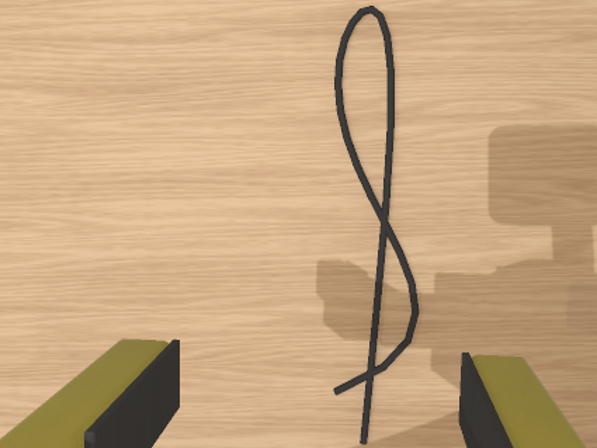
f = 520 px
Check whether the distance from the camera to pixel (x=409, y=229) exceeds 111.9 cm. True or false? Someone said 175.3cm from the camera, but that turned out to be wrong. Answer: False
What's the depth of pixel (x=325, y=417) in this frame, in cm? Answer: 31.4 cm
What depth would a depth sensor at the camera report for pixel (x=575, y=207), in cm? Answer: 28 cm
